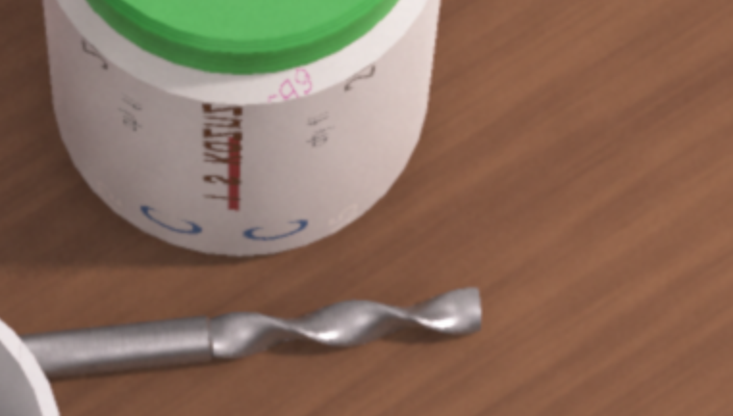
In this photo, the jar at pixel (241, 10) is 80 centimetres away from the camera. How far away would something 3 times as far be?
240 centimetres

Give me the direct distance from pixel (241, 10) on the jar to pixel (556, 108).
13.5 centimetres

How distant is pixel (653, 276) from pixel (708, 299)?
1.3 centimetres

